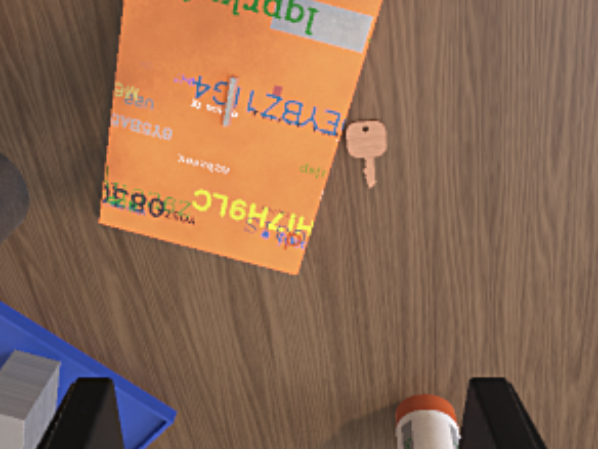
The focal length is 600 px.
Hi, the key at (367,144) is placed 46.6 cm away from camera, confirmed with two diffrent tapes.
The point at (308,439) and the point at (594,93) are 44.2 cm apart.
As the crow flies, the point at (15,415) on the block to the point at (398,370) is 36 cm.
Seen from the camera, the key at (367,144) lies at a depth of 46.6 cm.
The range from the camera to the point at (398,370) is 59.2 cm.
